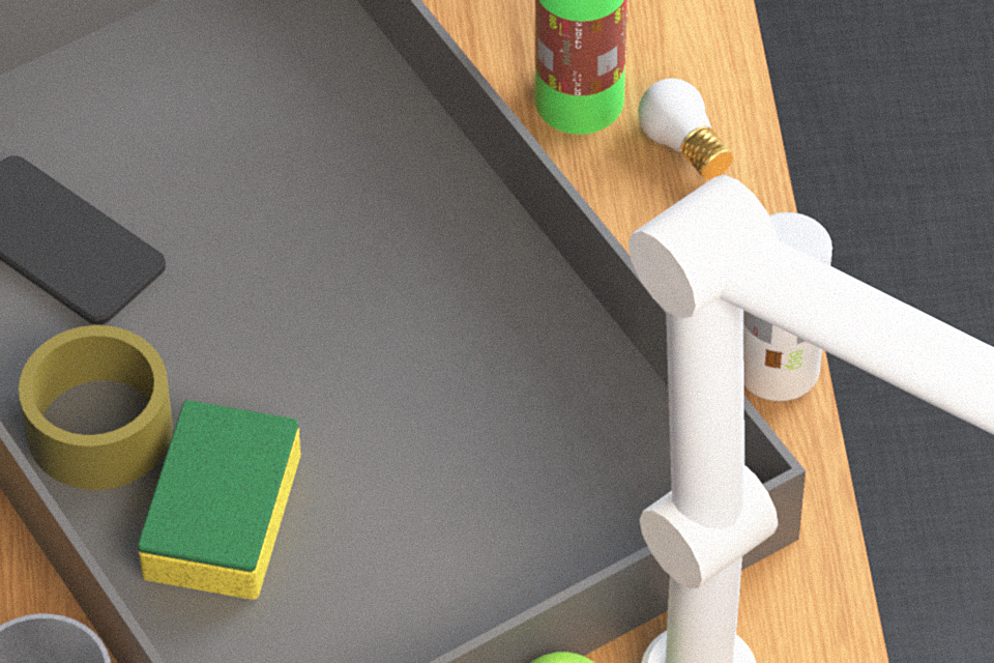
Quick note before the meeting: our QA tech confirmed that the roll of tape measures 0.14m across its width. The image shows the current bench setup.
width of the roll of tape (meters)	0.14
